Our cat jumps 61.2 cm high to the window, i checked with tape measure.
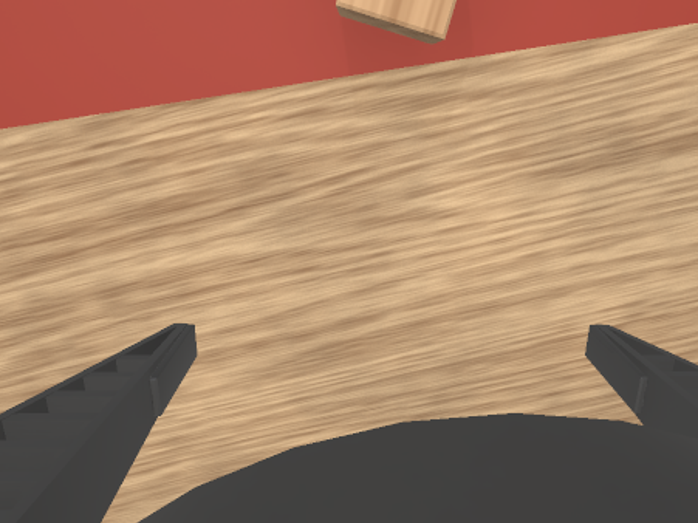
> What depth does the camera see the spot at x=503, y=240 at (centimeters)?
23.2 centimeters
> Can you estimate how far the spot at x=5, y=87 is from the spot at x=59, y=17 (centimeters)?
3.6 centimeters
